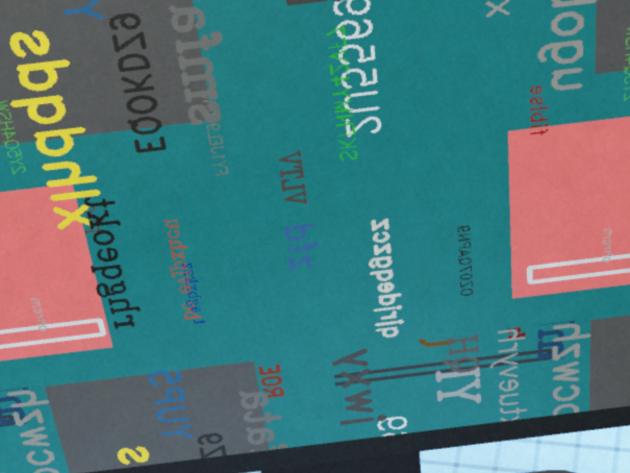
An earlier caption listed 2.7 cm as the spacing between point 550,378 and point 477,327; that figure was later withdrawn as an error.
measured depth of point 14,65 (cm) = 50.4
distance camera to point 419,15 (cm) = 50.3
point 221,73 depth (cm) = 51.2
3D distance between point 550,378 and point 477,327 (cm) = 3.7
